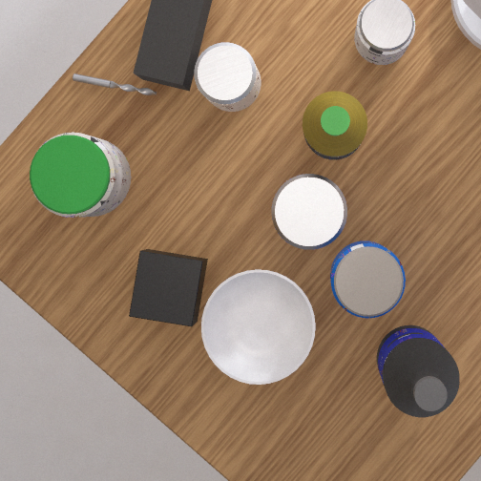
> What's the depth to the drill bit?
1.57 meters.
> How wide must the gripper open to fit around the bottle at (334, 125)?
0.07 meters.
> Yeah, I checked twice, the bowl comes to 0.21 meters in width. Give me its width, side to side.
0.21 meters.
